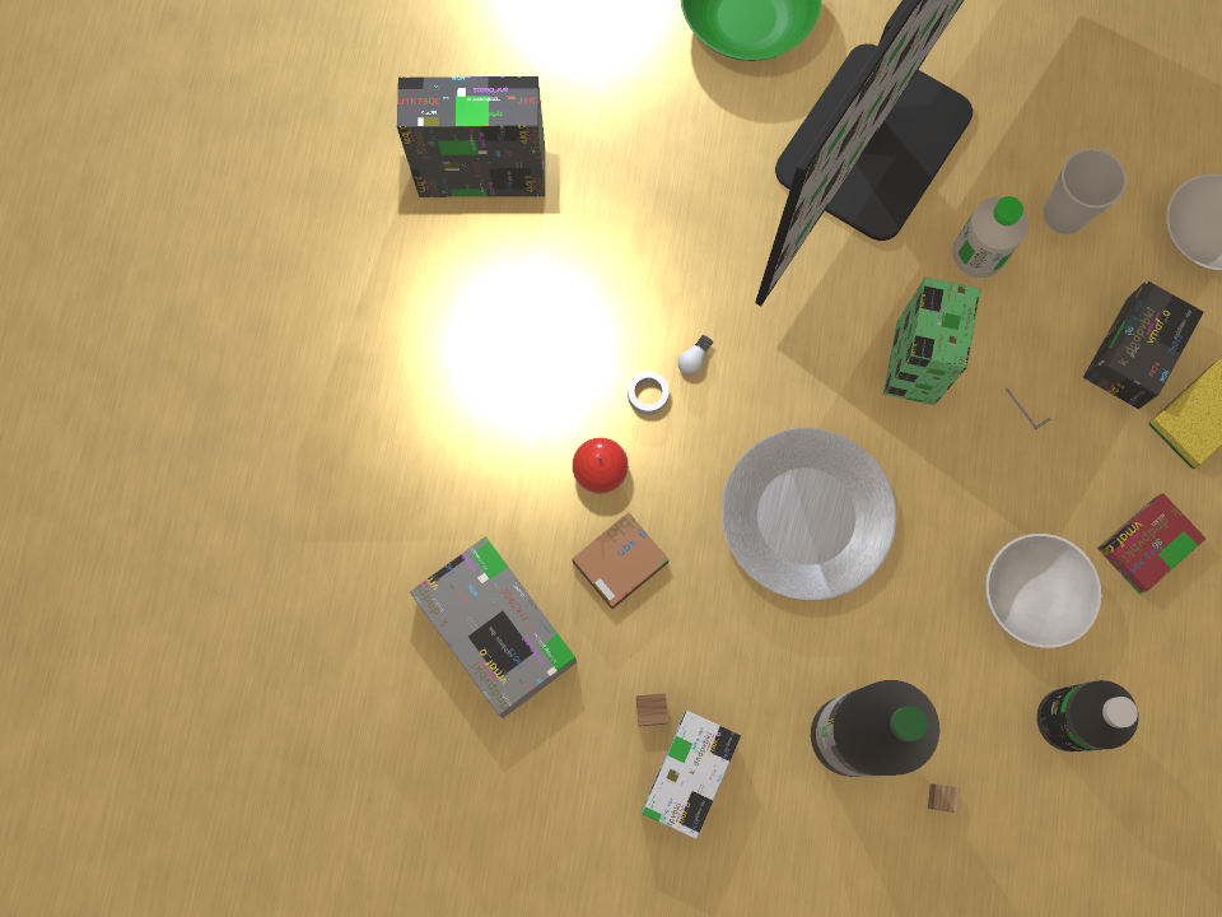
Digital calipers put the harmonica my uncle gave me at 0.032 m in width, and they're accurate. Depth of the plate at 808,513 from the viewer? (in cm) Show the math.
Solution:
Actual span ≈ 19.5 cm
Edge pixels: (722, 513), (895, 513)
Span in pixels = 895 − 722 = 173 px
Focal length ≈ 1380 px
Distance = focal length × actual span ÷ span in pixels = 1380 × 19.5 ÷ 173 = 155.5 cm
